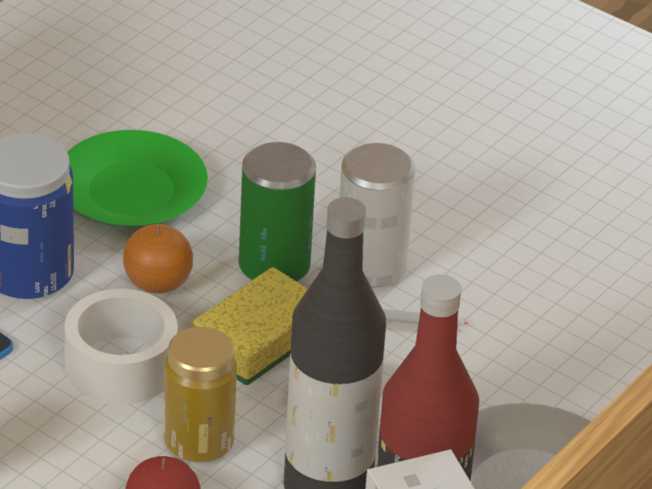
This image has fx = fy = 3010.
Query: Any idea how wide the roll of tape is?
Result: approximately 0.09 metres
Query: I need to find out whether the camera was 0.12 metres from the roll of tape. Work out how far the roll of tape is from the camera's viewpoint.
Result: approximately 2.67 metres
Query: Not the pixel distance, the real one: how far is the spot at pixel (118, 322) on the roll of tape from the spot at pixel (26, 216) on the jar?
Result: approximately 0.13 metres
